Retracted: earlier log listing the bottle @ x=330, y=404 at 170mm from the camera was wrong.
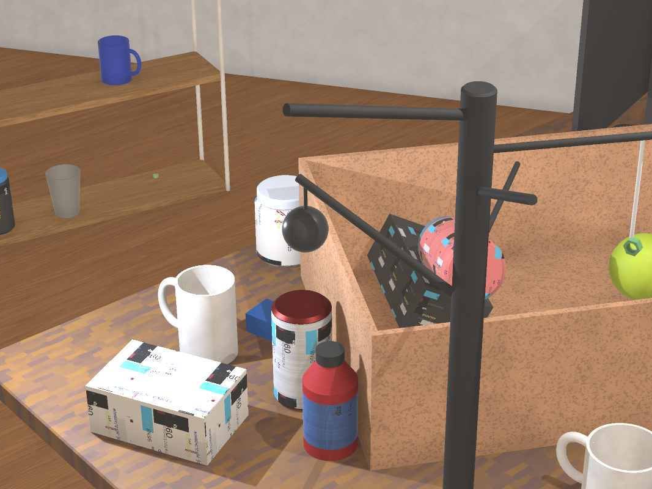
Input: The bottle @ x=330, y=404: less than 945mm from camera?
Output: nope
